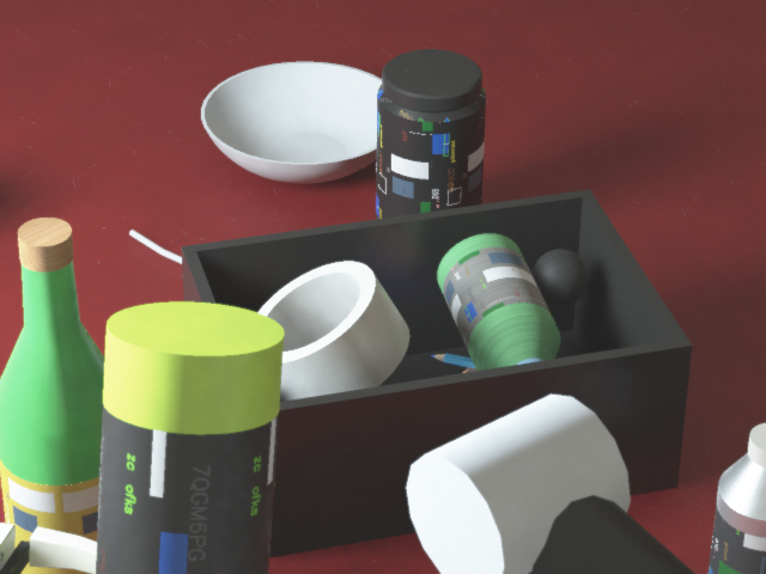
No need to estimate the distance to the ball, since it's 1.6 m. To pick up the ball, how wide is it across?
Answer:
0.04 m
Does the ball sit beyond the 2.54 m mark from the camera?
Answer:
No
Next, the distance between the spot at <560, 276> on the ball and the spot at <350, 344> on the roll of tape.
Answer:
0.19 m
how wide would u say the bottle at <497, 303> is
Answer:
0.06 m
